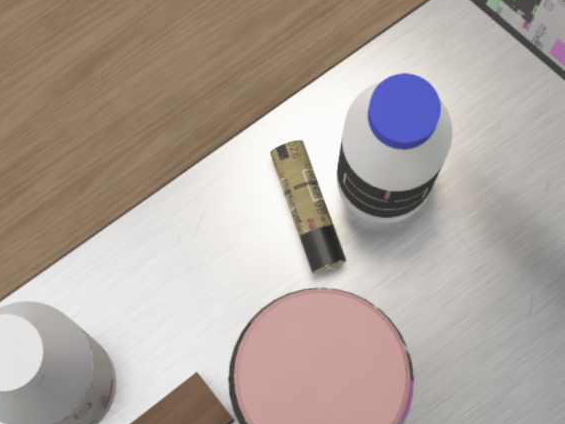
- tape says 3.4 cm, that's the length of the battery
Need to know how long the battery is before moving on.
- 3.4 cm
